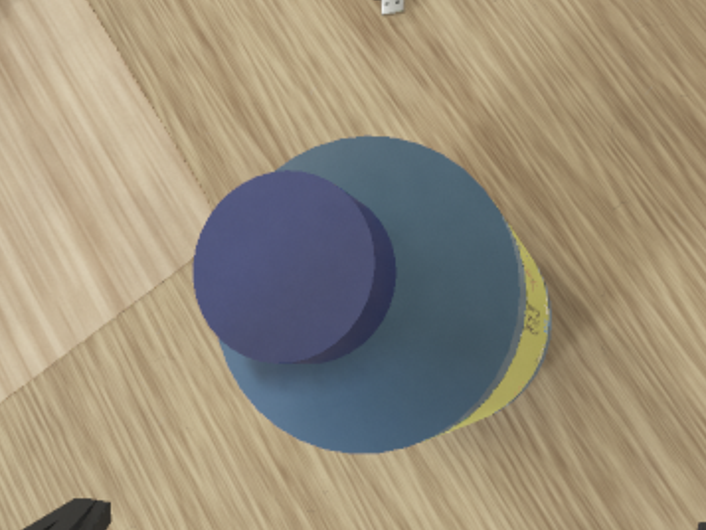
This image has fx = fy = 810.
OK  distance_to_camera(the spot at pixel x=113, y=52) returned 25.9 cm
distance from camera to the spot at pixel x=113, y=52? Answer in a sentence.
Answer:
The distance from the camera to the spot at pixel x=113, y=52 is 25.9 cm.
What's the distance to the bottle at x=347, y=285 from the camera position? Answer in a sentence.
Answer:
The bottle at x=347, y=285 is at a depth of 10.5 cm.
